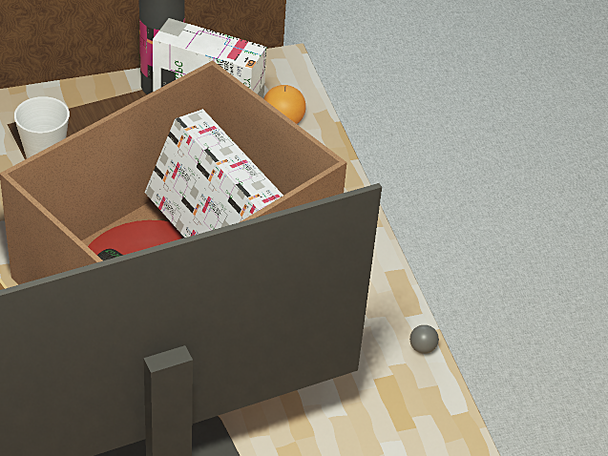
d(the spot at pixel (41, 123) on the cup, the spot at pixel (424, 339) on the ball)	2.4 feet.
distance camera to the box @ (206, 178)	7.5 feet.
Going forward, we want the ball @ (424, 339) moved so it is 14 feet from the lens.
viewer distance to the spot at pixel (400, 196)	12.1 feet.
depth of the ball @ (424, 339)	7.4 feet.
